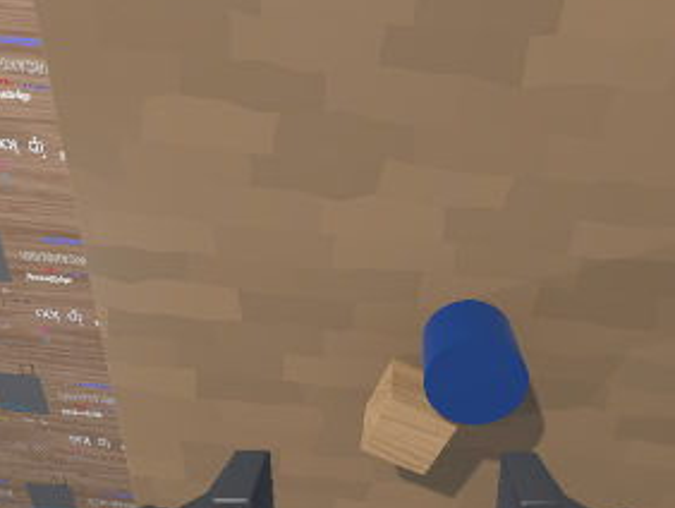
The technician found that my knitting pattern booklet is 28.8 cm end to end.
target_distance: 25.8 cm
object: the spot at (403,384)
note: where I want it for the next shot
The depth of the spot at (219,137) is 21.8 cm.
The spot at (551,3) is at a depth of 18.4 cm.
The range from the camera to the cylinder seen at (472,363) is 19.9 cm.
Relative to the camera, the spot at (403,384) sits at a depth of 22.7 cm.
